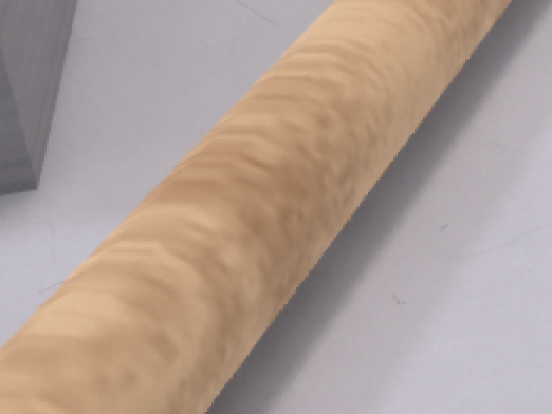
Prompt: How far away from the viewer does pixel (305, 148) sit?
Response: 27 centimetres

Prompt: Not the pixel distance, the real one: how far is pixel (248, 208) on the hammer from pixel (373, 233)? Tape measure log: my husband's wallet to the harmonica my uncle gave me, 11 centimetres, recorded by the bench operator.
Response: 4 centimetres

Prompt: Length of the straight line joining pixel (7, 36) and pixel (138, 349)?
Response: 11 centimetres

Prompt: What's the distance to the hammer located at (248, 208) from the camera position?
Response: 25 centimetres

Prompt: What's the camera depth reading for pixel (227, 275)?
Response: 24 centimetres

